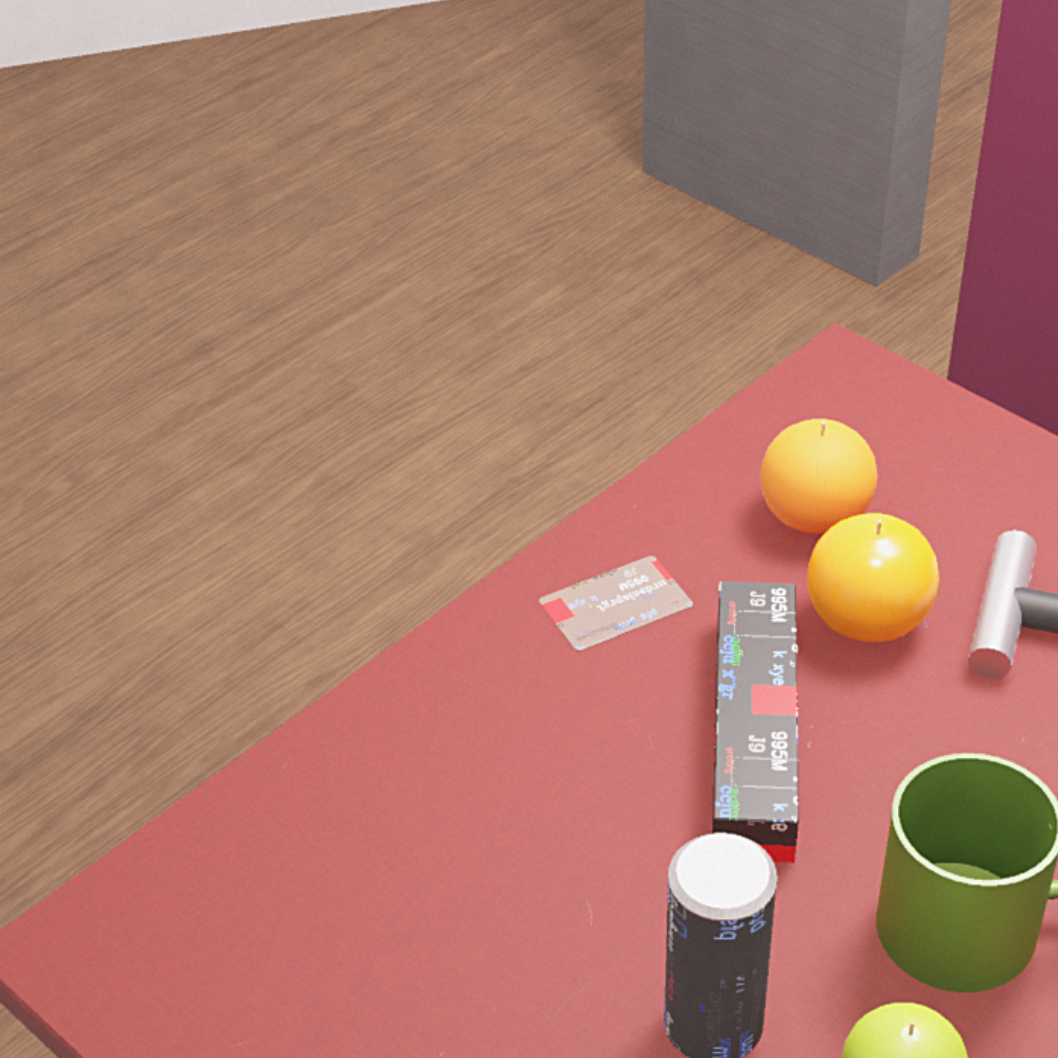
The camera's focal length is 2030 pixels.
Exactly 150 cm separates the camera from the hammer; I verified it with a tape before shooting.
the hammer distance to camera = 150 cm.
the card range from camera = 155 cm.
